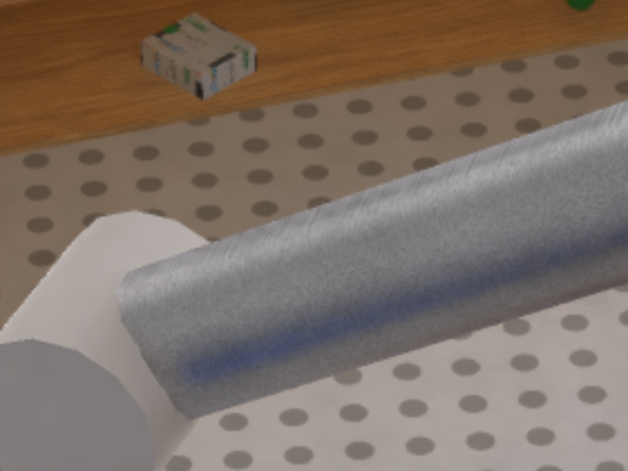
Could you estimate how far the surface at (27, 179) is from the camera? The depth is 3.45m.
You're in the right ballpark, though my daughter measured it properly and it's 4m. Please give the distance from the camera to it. The camera is 4m from the surface at (27, 179).
